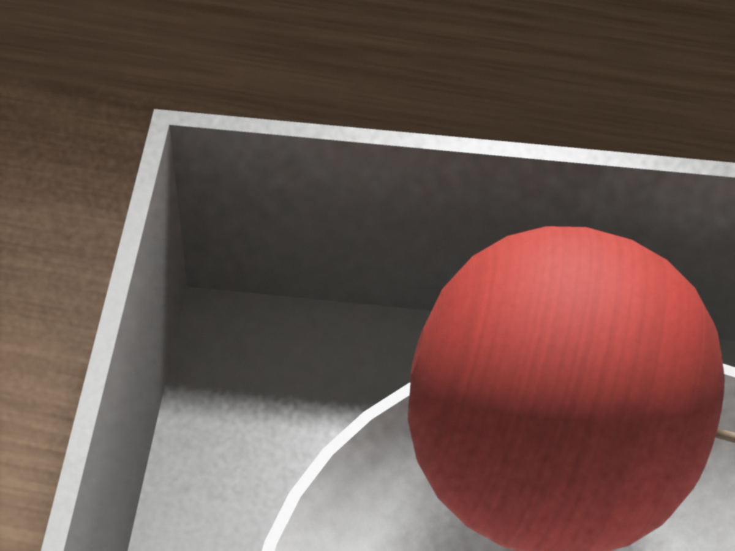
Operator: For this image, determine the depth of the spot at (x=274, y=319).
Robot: Roughly 59cm
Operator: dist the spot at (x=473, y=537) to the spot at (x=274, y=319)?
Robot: Roughly 9.8cm
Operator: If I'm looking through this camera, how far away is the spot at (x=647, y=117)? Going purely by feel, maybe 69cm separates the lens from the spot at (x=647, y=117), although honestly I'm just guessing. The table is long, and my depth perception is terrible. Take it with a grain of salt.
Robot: Roughly 64.4cm
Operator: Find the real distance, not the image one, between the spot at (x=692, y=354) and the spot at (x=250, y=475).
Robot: Roughly 14.9cm
